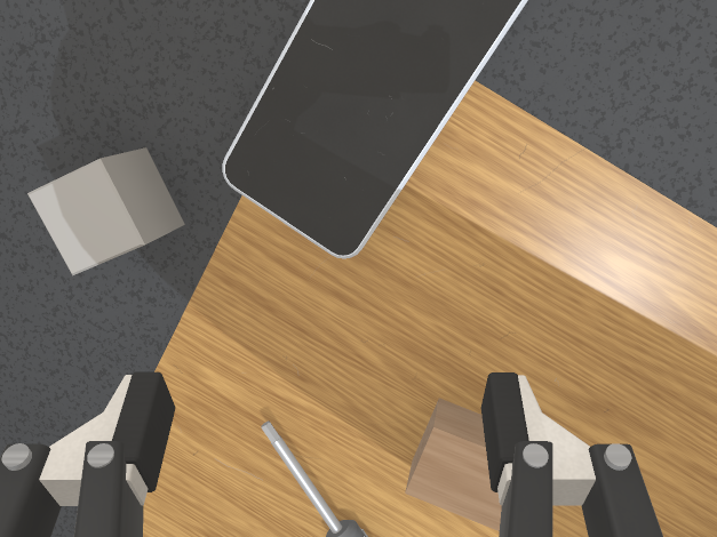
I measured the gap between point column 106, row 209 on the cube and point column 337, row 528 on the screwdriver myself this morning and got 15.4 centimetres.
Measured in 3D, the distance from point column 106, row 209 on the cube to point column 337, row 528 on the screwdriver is 15.4 centimetres.
